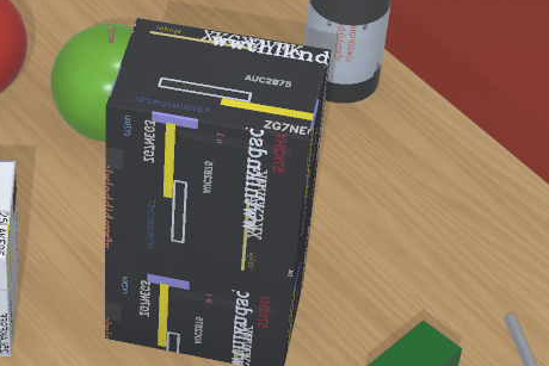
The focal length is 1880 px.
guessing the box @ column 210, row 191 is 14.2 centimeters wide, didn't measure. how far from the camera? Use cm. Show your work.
Real size: about 9.5 cm
Endpoints: (105, 183), (311, 207)
Apparent size = sqrt((311 - 105)^2 + (207 - 183)^2) = 207 px
Distance from the camera = focal length * real size / apparent size = 1880 * 9.5 / 207 = 86.3 cm
